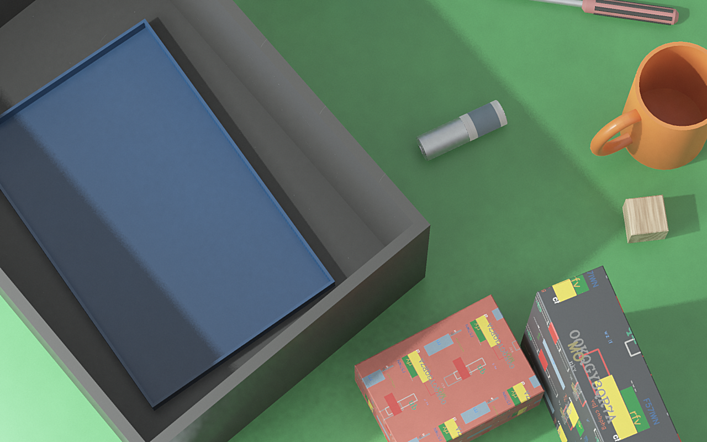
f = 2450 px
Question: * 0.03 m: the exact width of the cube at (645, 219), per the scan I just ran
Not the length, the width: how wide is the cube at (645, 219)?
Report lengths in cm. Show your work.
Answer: Physical size ≈ 3.0 cm (given)
There's nothing to calculate: the width is 3.0 cm.
